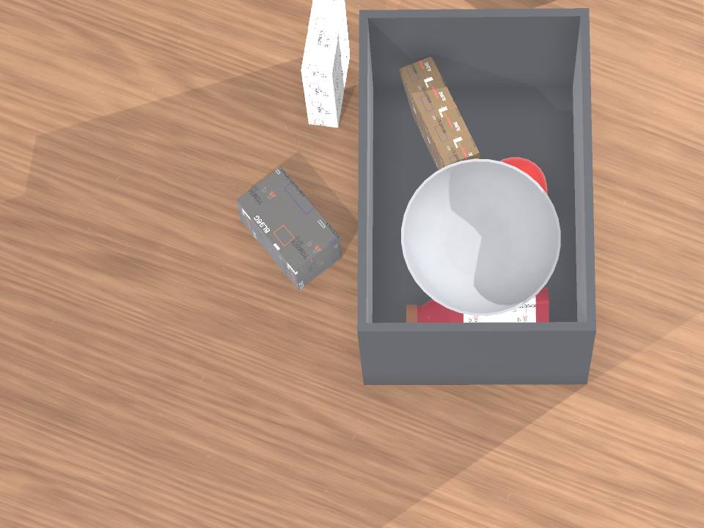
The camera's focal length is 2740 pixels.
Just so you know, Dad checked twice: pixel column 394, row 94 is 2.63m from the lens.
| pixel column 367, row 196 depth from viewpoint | 2.42m |
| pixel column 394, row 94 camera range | 2.63m |
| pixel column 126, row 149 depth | 2.63m |
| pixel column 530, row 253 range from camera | 2.45m |
